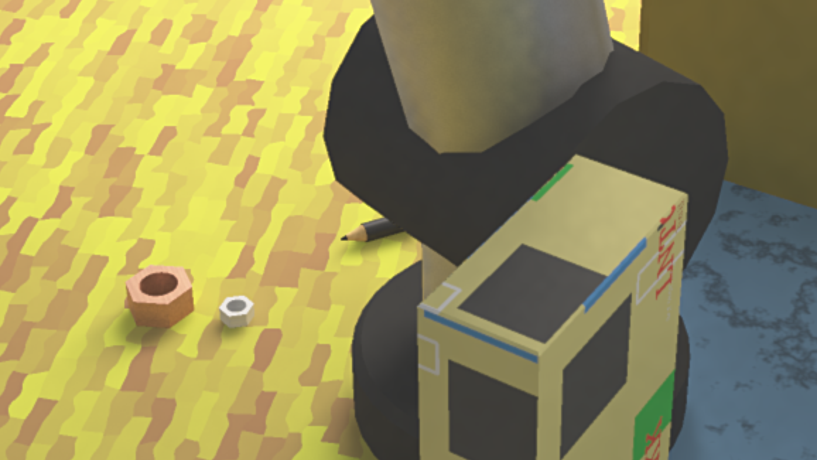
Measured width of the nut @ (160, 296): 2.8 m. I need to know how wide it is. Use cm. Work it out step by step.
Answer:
2.8 m can't be right, so I'll go by the picture.
Depth ≈ 77.3 cm
Endpoints: (127, 299), (193, 293)
Span in pixels = √((193 − 127)² + (299 − 293)²) = 66 px
Focal length ≈ 1790 px
Actual span = depth × span in pixels / focal length = 77.3 × 66 / 1790 = 2.9 cm
